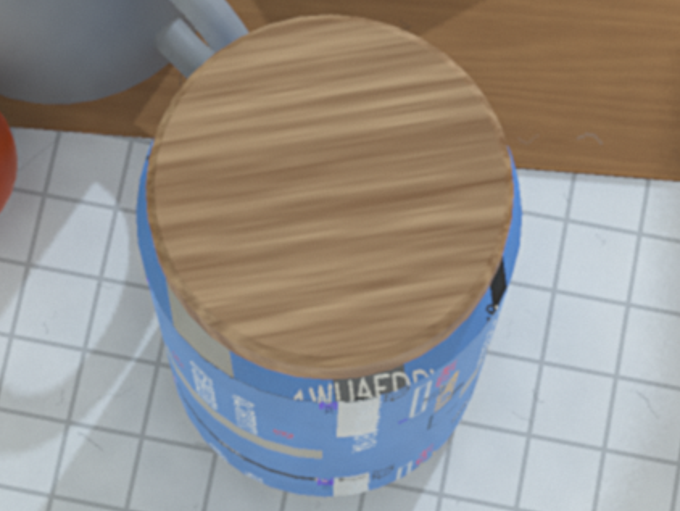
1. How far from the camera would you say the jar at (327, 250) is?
46.9 cm
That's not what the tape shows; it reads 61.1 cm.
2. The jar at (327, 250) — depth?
61.1 cm
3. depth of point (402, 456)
74.1 cm
